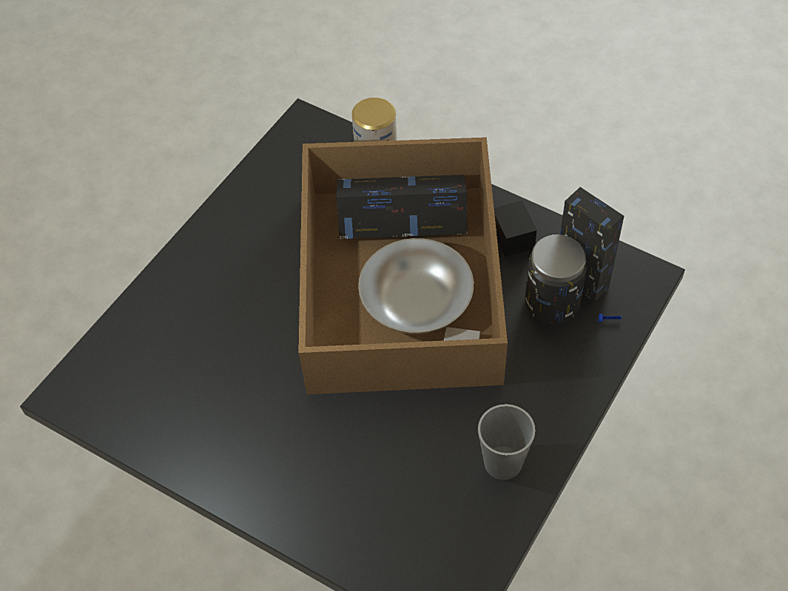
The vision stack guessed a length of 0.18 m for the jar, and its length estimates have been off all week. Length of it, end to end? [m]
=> 0.14 m.
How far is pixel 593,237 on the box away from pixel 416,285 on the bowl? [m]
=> 0.31 m.
